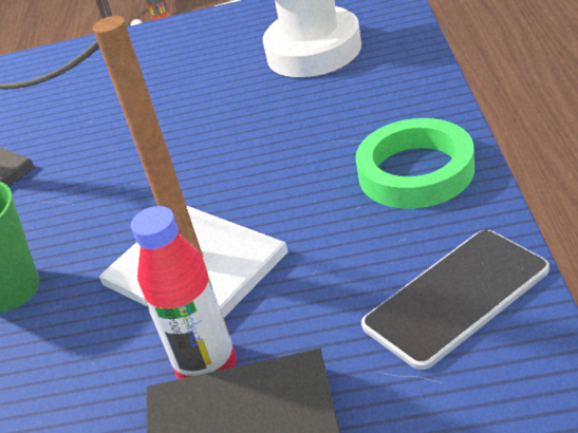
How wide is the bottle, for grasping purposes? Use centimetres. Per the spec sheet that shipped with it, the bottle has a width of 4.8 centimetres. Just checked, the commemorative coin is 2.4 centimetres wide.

4.8 centimetres

